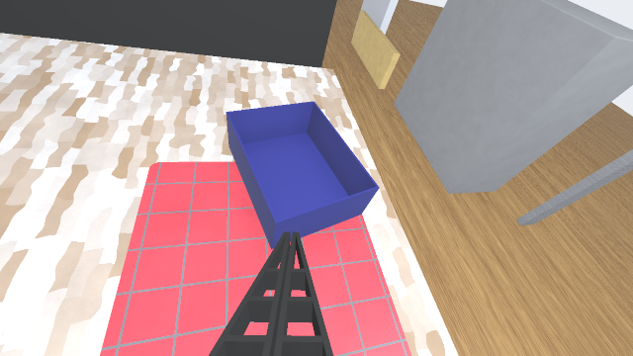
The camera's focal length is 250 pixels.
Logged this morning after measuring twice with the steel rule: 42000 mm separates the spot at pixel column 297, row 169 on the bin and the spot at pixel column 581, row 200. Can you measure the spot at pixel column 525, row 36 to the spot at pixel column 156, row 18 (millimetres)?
About 1388 mm apart.
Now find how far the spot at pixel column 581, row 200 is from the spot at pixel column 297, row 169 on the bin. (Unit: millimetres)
42000 mm can't be right. It looks like about 2299 mm.
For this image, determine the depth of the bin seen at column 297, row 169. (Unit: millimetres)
The bin seen at column 297, row 169 sits about 412 mm away.
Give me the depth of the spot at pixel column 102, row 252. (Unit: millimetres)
Maybe 280 mm.
